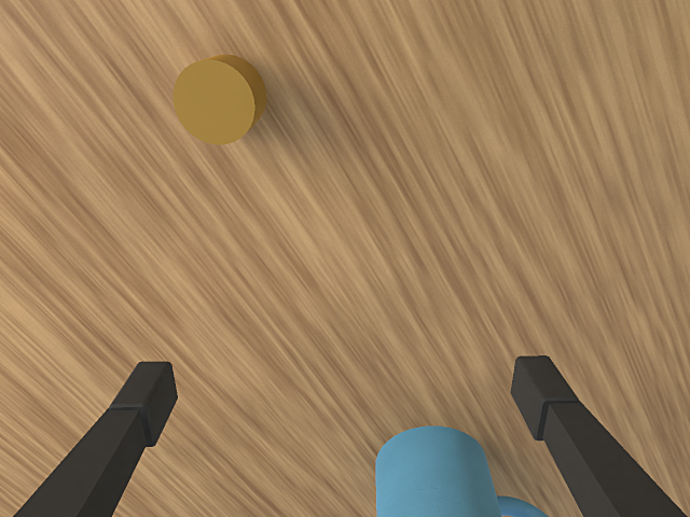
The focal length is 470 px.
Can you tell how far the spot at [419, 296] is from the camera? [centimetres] 23.3
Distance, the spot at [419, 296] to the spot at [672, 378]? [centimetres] 14.4
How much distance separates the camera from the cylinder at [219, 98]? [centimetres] 17
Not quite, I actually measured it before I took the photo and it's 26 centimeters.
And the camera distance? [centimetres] 26
